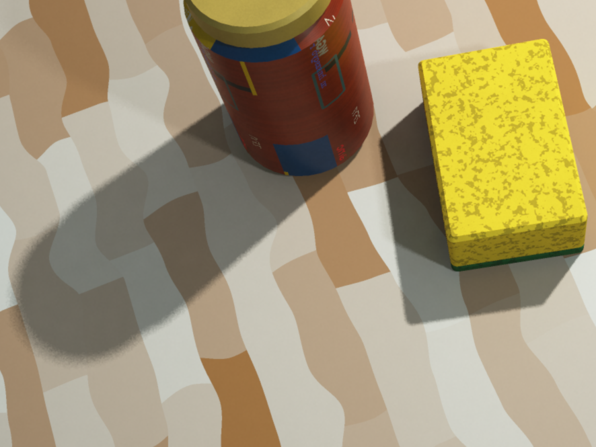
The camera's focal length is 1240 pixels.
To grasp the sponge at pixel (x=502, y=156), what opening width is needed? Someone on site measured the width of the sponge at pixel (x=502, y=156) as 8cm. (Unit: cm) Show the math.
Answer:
Real span = 8.0 cm (given)
Answer: 8.0 cm
